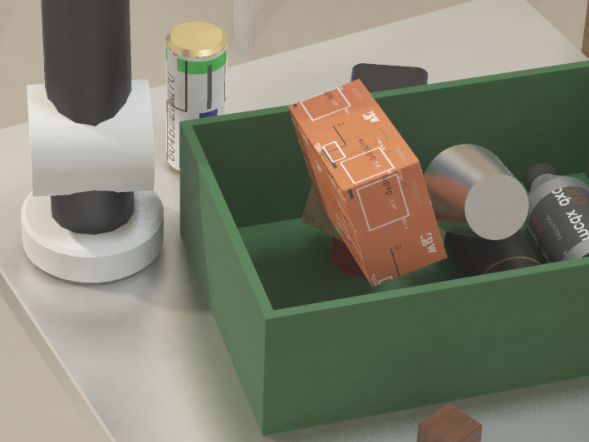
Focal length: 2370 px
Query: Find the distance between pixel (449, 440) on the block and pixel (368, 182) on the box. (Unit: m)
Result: Somewhere around 0.21 metres.
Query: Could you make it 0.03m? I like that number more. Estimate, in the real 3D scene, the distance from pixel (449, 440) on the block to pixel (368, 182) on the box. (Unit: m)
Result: 0.21 metres or so.
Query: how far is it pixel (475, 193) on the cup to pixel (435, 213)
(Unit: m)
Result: roughly 0.07 metres
